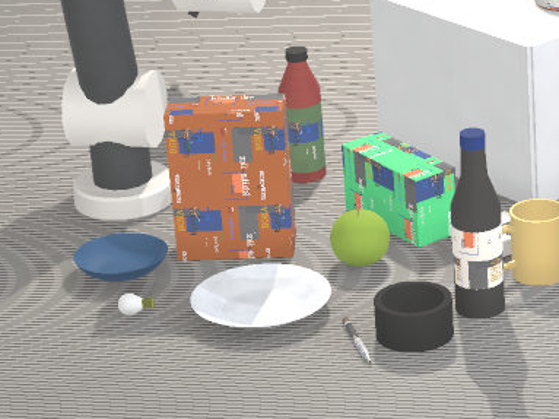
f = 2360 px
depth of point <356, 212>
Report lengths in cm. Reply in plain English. 298 centimetres from the camera.
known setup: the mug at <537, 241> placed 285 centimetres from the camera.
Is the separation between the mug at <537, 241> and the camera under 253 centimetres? No.
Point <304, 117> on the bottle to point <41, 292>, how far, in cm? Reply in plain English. Straight line: 45 centimetres.
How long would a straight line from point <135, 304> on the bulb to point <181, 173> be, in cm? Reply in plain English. Straight line: 19 centimetres.
